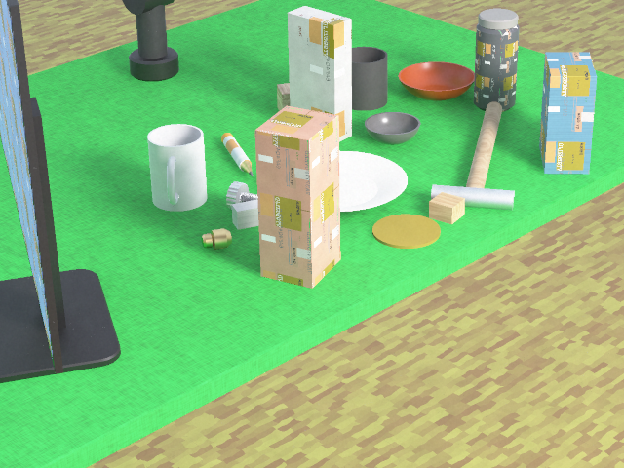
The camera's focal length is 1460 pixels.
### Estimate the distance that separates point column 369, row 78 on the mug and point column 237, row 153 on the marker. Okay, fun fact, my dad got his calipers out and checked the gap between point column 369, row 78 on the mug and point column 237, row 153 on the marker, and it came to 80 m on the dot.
It looks closer to 0.27 m, so I'd double-check that 80 m.

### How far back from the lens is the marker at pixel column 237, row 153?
2.11 m

